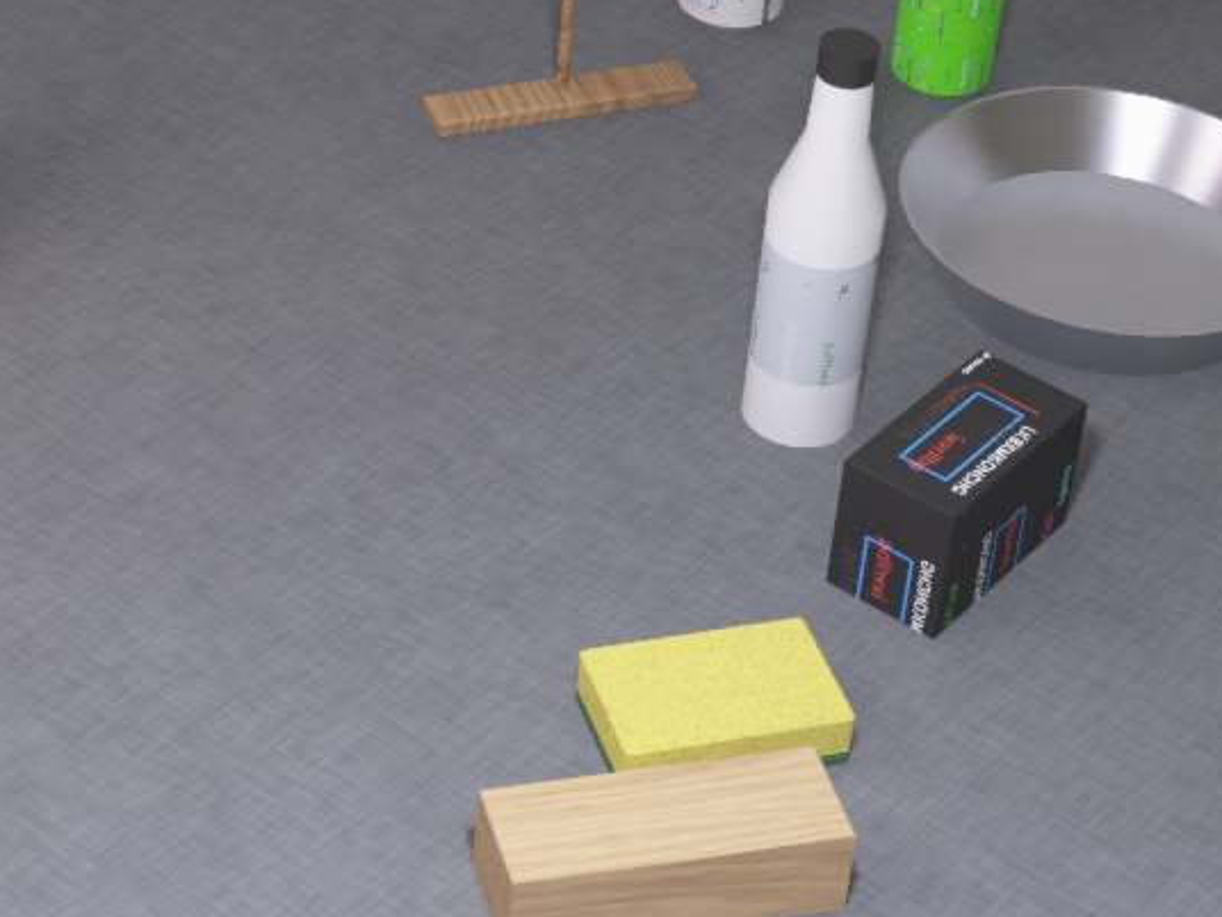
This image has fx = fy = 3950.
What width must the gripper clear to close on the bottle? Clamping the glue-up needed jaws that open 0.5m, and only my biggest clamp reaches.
0.06m
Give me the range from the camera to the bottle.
1.99m
